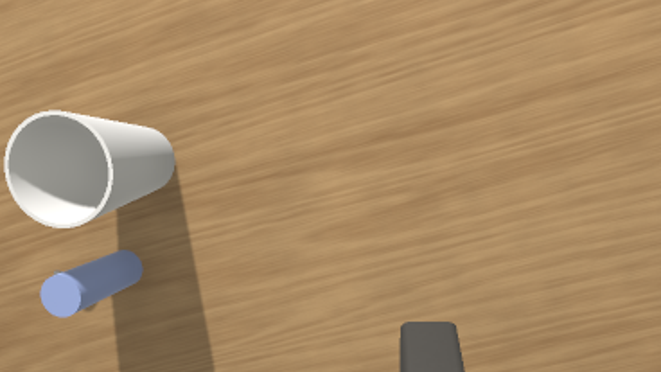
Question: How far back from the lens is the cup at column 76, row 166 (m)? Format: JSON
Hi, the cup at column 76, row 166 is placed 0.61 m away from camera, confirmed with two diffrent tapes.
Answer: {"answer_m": 0.61}

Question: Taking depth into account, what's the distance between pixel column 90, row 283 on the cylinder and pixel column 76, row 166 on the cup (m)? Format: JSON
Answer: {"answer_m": 0.12}

